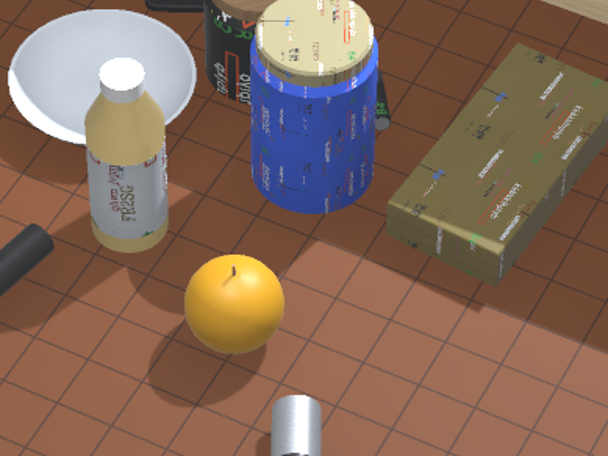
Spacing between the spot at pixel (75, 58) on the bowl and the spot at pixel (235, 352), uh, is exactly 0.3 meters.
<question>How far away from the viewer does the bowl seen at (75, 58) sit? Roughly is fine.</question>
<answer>2.1 meters</answer>
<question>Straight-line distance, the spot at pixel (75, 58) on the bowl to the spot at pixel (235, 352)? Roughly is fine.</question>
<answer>0.3 meters</answer>
